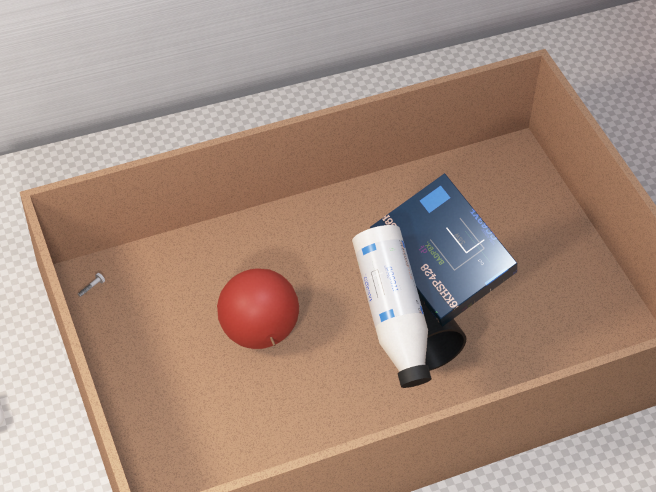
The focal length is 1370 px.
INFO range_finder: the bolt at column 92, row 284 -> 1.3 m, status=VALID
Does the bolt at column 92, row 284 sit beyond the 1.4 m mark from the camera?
no

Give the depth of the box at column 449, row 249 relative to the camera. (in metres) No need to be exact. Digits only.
1.2

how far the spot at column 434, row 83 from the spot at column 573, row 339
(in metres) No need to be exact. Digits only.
0.3

